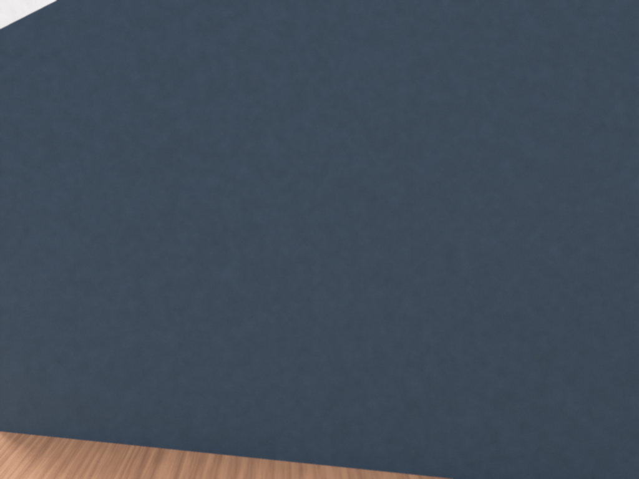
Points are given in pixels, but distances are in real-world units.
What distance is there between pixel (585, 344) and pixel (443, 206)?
4.9 centimetres
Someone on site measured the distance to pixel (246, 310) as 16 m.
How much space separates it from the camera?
It looks closer to 16 centimetres, so I'd double-check that 16 m.
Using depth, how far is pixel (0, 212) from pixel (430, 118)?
17.7 centimetres
